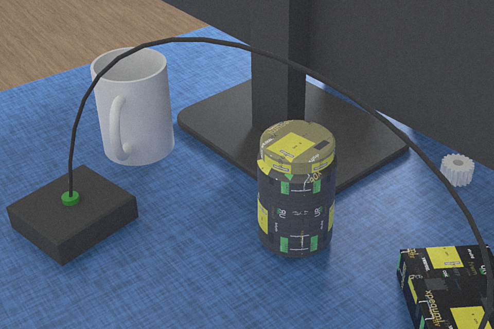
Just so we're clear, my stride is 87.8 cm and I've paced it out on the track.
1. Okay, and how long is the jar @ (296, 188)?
around 11.8 cm
